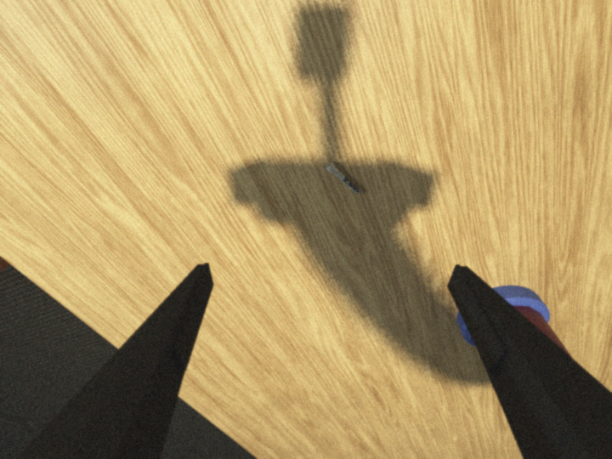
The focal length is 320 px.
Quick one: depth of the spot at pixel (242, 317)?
384 mm
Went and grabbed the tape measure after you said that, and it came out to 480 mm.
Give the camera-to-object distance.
480 mm
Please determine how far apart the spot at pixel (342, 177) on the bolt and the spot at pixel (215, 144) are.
134 mm
